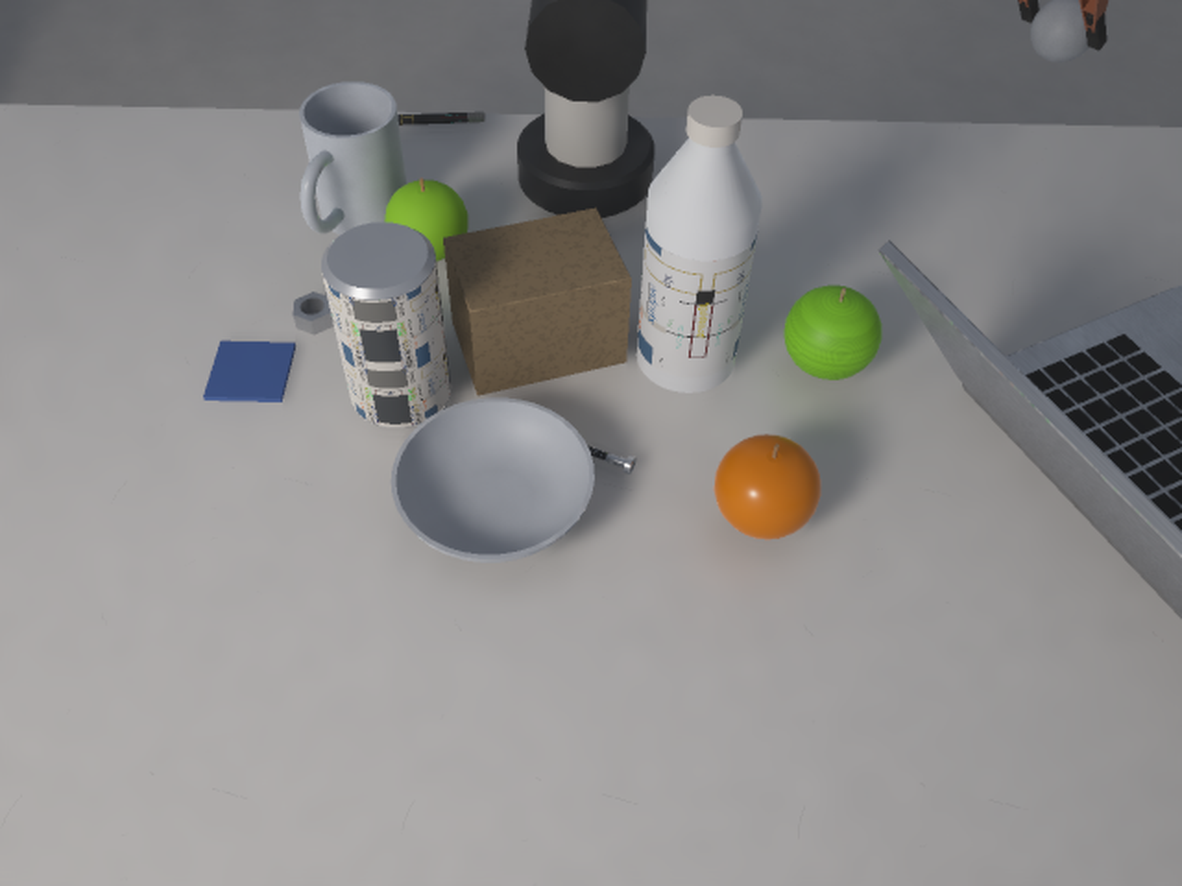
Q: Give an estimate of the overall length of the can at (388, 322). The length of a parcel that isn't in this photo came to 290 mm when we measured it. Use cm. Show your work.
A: Depth ≈ 68.7 cm
Edges: (373, 224), (399, 427)
Size in the image = √((399 - 373)² + (427 - 224)²) = 205 px
Focal length ≈ 1120 px
Actual size = depth × size in the image / focal length = 68.7 × 205 / 1120 = 12.6 cm
